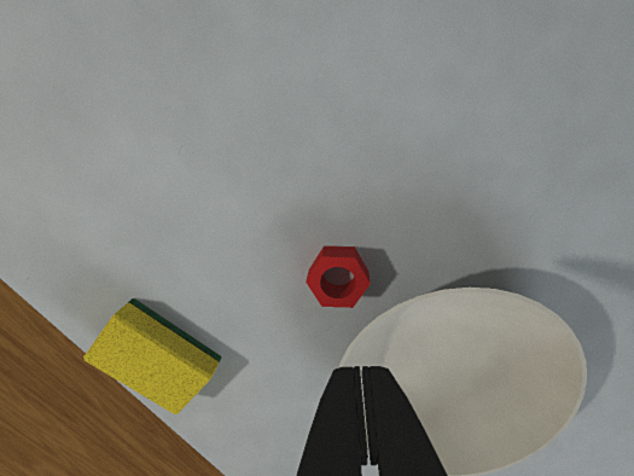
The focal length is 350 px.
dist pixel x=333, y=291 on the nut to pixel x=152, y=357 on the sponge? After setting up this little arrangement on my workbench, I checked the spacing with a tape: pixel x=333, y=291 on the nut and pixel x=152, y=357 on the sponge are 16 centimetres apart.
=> 16 centimetres
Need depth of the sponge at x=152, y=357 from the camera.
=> 29.3 centimetres
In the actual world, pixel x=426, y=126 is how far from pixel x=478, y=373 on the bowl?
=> 21.5 centimetres
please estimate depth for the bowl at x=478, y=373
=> 30.1 centimetres
